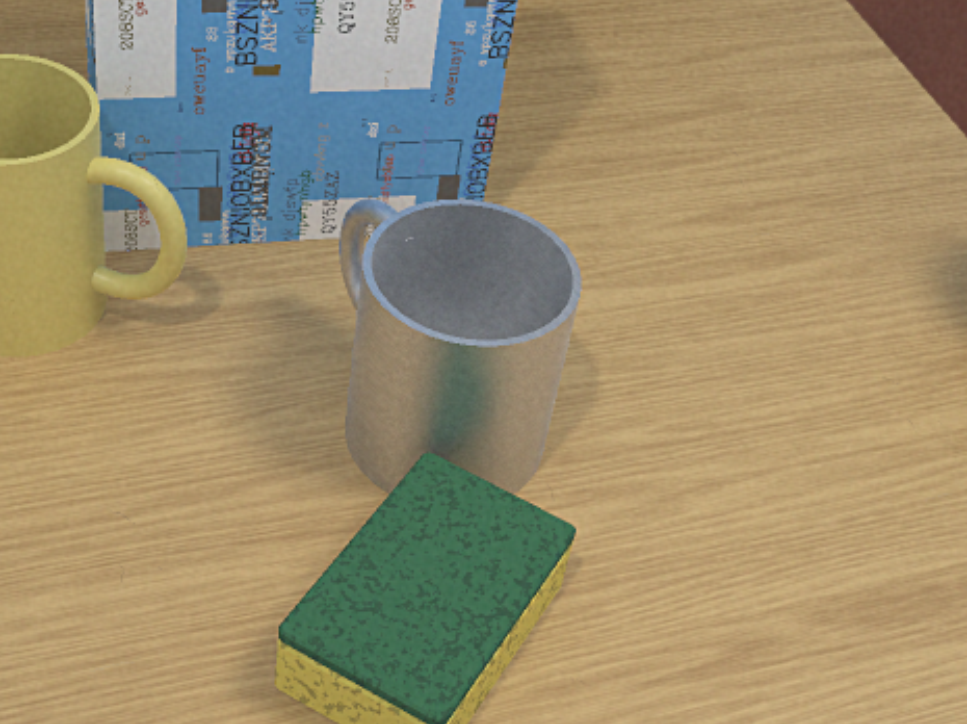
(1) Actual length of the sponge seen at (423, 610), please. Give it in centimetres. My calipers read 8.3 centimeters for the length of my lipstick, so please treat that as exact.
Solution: 10 centimeters.
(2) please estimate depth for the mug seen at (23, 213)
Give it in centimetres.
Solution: 58 centimeters.
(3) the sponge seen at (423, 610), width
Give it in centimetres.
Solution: 6.7 centimeters.
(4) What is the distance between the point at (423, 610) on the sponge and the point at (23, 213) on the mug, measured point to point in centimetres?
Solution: 20.6 centimeters.
